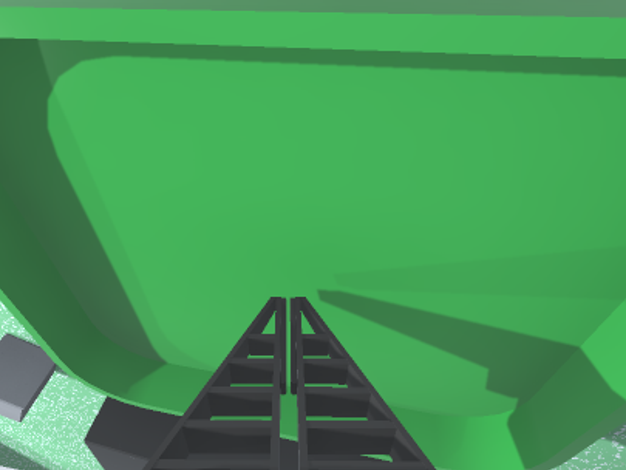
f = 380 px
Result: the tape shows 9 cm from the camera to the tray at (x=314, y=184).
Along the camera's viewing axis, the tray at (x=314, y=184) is 9 cm out.
